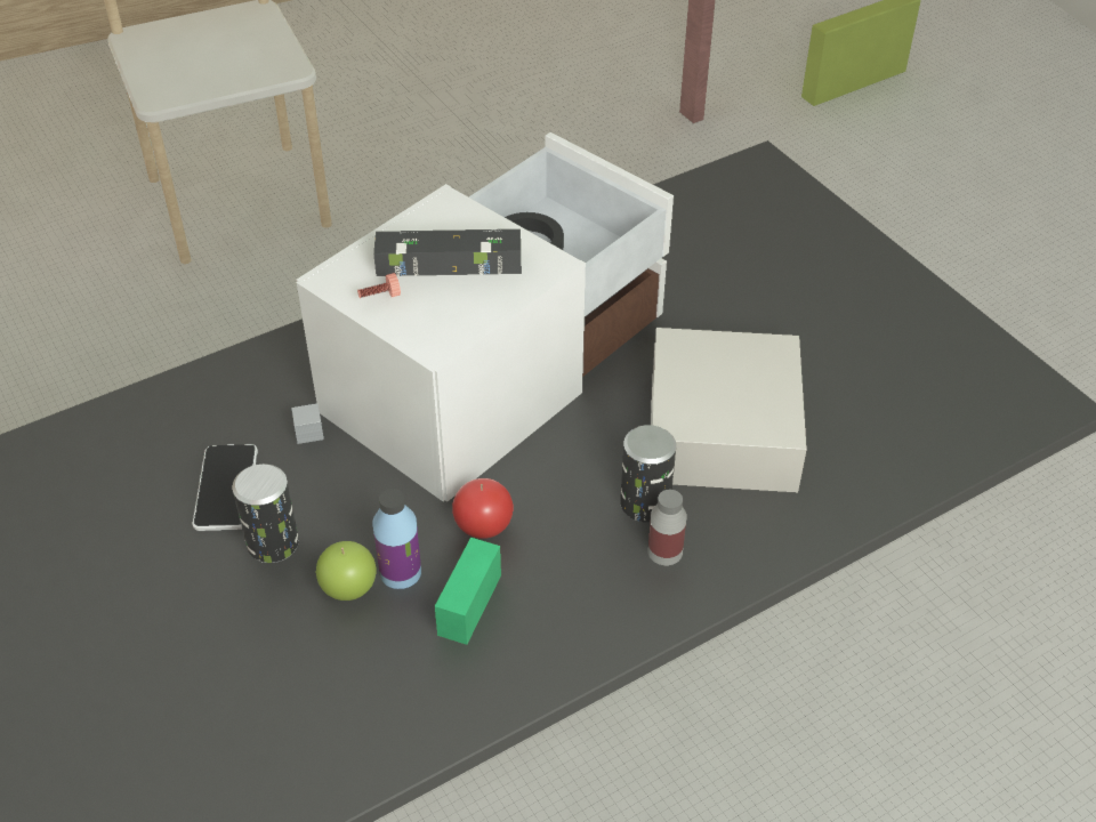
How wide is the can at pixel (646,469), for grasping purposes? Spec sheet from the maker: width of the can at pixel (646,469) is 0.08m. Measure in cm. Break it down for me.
Physical size ≈ 8.0 cm (your figure)
So the width is 8.0 cm.
